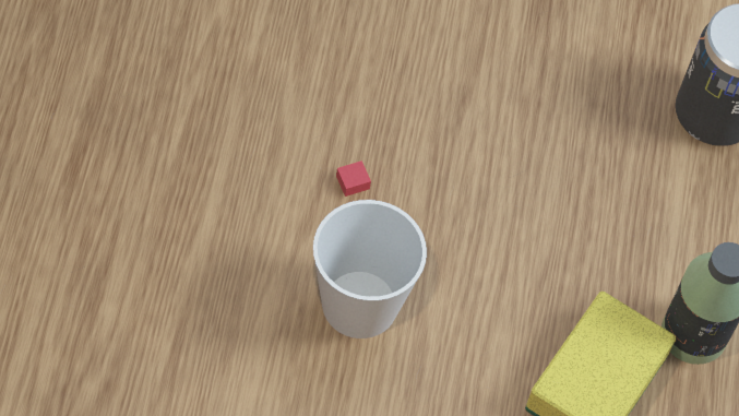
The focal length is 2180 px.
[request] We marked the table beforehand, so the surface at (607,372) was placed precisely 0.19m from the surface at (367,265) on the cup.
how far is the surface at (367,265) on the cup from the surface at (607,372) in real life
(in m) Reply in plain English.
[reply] I get 0.19m.
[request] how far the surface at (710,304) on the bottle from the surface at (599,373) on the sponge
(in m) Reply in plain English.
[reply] I get 0.09m.
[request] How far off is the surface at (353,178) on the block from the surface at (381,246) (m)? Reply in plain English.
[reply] It comes to 0.08m.
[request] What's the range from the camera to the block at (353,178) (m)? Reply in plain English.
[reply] Depth: 1.6m.
